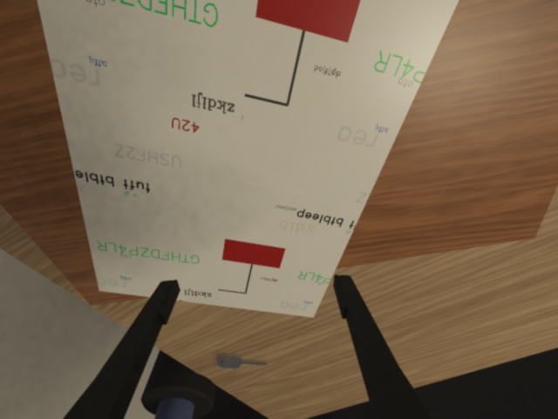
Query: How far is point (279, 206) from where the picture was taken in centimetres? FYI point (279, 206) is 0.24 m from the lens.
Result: 24 centimeters
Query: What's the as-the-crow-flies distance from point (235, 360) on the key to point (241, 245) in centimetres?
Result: approx. 21.9 centimeters
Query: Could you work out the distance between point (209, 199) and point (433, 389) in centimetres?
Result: approx. 329 centimeters
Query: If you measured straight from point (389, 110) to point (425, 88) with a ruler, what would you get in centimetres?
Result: approx. 2.9 centimeters
